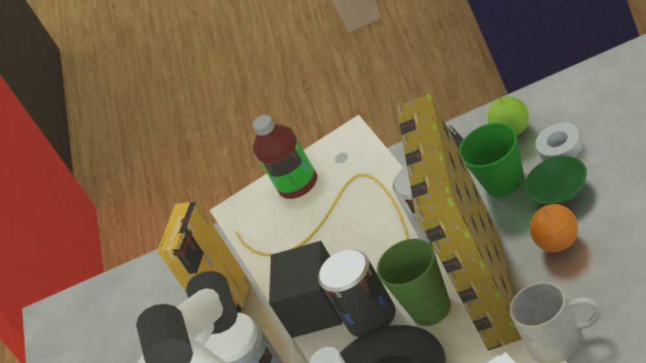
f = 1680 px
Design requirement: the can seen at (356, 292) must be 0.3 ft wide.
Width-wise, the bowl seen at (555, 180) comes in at 0.3 ft.
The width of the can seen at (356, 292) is 0.2 ft.
